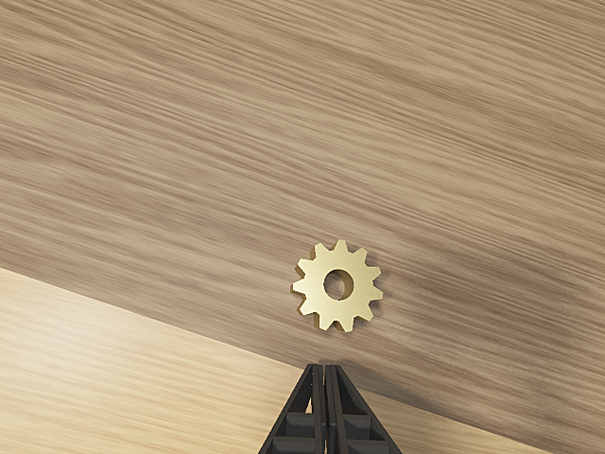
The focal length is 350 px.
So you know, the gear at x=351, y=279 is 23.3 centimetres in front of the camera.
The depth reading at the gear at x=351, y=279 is 23.3 centimetres.
